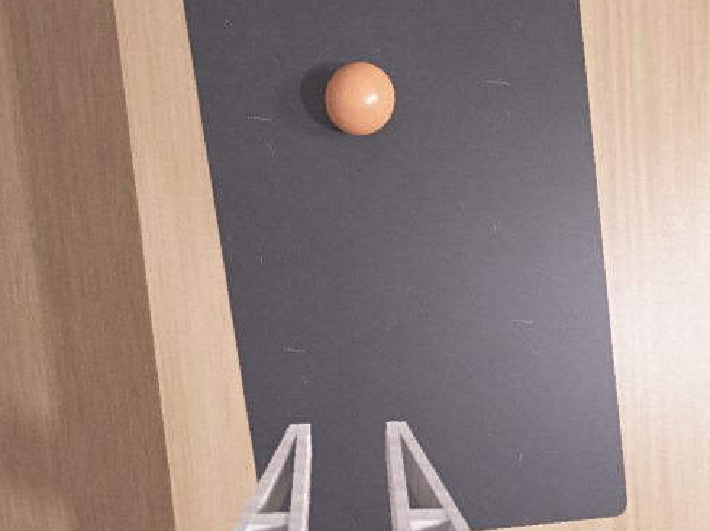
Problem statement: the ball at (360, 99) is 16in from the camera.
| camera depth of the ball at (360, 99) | 16in |
